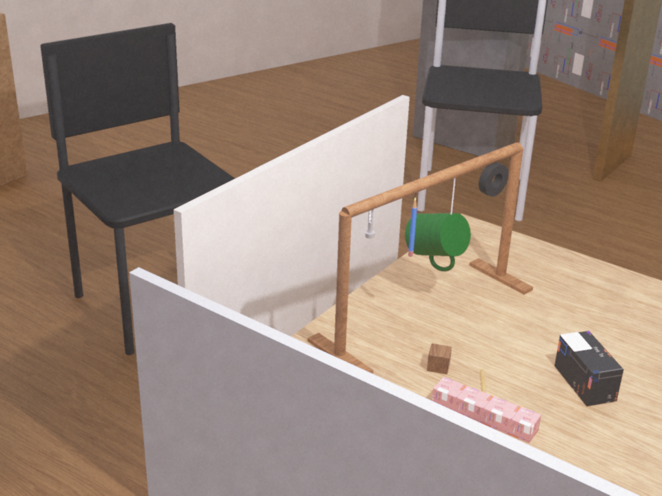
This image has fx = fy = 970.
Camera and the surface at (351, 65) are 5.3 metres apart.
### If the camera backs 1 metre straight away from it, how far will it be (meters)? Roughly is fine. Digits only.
6.3

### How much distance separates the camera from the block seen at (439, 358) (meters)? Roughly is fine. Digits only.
1.8

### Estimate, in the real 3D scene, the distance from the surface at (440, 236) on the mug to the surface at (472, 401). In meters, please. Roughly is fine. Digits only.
0.4

